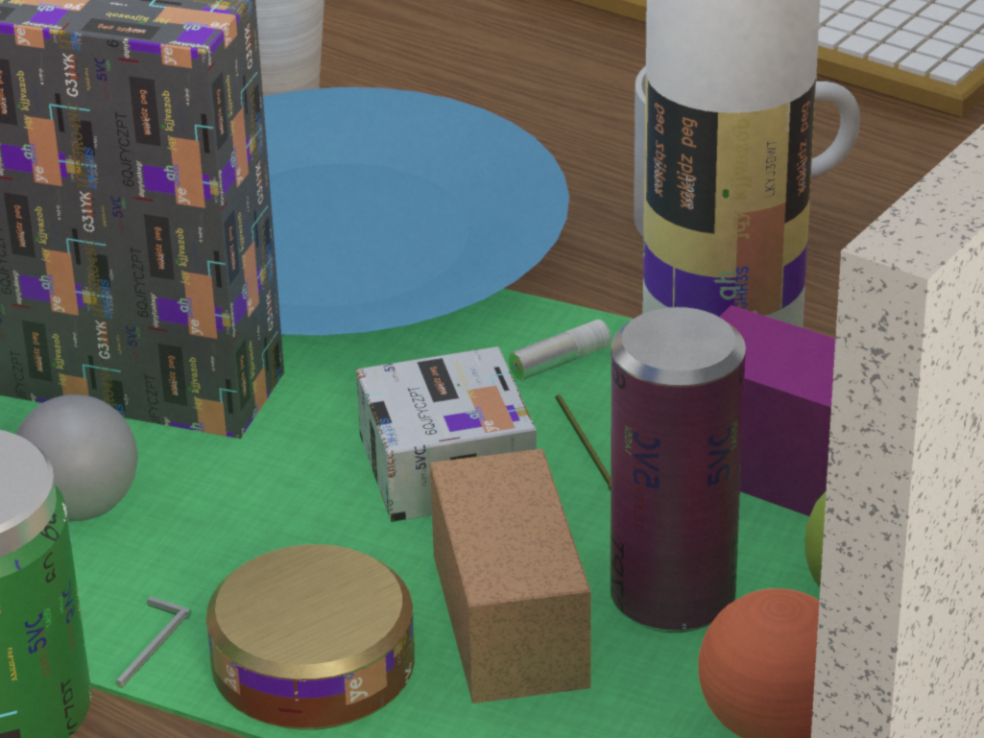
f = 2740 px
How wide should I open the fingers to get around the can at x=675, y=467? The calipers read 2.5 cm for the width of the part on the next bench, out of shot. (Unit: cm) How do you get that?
Depth ≈ 111.1 cm
Edges: (610, 468), (740, 471)
Span in pixels = sqrt((740 - 610)^2 + (471 - 468)^2) = 130 px
Real span = depth * span in pixels / focal length = 111.1 * 130 / 2740 = 5.3 cm
